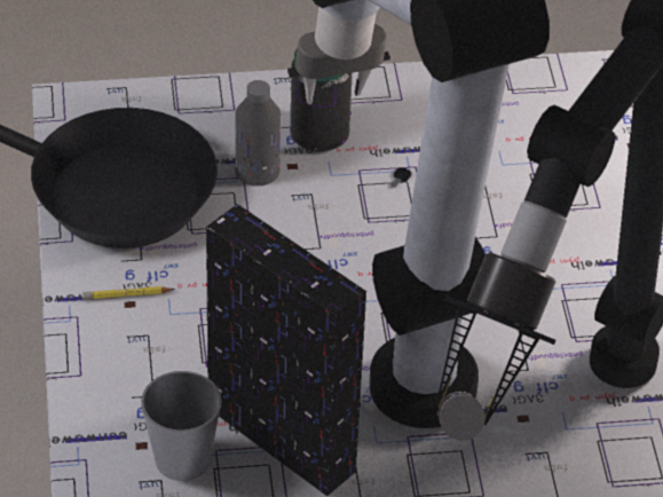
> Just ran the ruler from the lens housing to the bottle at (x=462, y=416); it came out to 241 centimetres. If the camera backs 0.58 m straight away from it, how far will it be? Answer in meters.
It works out to 2.99 m.
